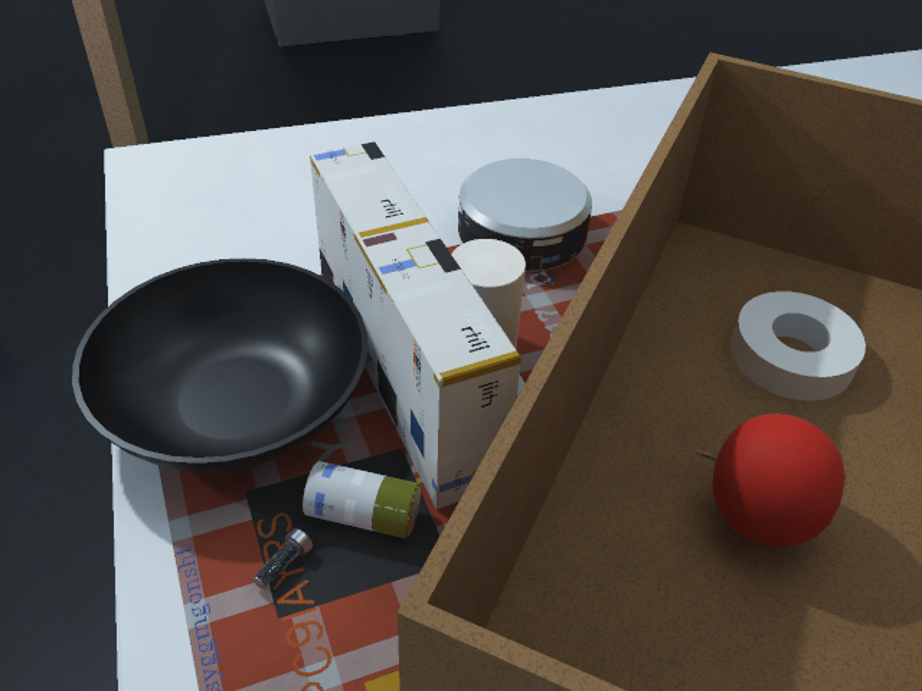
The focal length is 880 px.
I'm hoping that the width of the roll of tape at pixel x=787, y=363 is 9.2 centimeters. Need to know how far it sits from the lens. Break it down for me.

True size: about 6.7 cm
Endpoints: (738, 316), (853, 374)
Size in the image = sqrt((853 - 738)^2 + (374 - 316)^2) = 129 px
Distance from the camera = focal length * true size / size in the image = 880 * 6.7 / 129 = 45.7 cm
